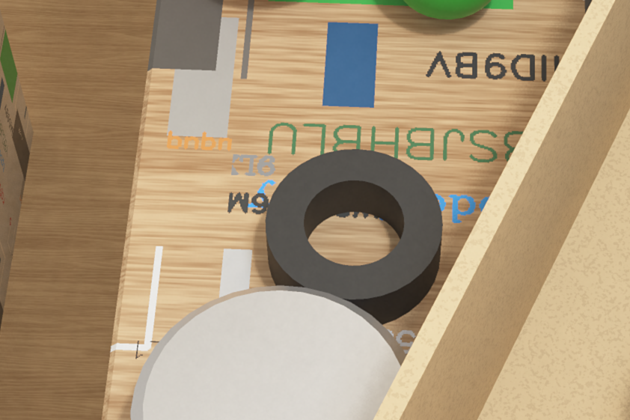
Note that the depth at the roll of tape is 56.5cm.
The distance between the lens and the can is 50.1cm.
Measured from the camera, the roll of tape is 56.5cm away.
